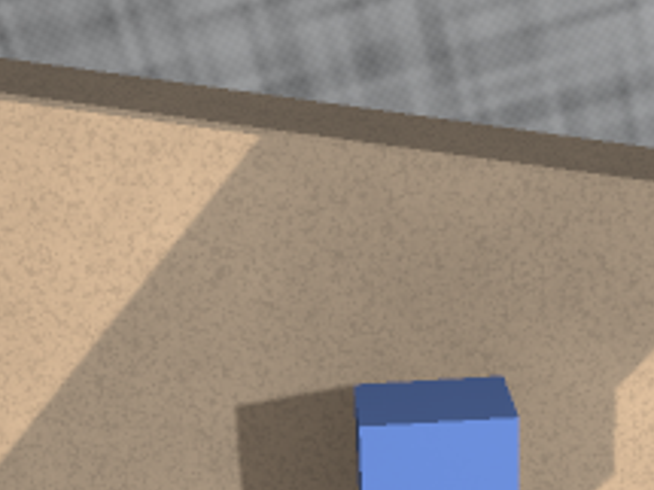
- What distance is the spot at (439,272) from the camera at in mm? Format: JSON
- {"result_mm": 198}
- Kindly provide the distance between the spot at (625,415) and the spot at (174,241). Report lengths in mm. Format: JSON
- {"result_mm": 70}
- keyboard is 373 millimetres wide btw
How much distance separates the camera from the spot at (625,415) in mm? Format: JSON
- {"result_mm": 206}
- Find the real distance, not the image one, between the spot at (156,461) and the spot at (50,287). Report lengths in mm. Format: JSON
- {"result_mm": 30}
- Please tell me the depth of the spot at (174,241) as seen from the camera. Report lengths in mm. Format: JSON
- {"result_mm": 195}
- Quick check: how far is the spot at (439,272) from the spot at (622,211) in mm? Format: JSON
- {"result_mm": 26}
